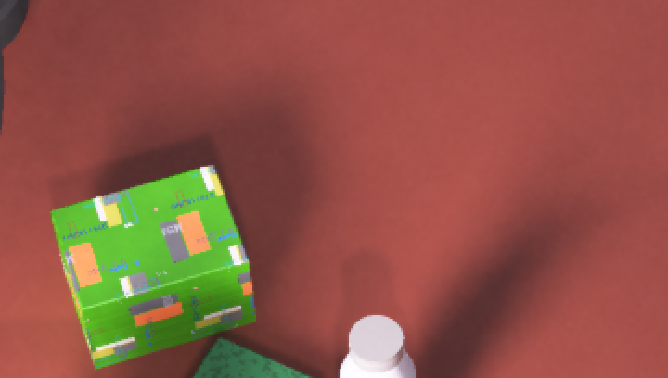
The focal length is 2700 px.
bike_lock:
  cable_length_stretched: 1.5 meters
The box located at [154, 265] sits 1.6 meters from the camera.
